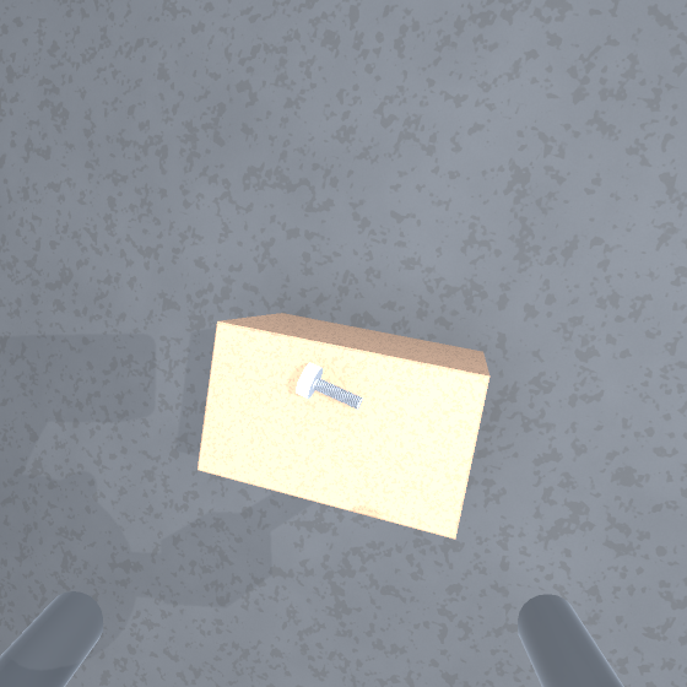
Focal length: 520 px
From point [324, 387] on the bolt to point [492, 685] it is 0.19 metres.
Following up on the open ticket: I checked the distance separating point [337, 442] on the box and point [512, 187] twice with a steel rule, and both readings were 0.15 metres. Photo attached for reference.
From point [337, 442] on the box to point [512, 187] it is 0.15 metres.
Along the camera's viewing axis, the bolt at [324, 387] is 0.19 metres out.
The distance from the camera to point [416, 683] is 0.29 metres.
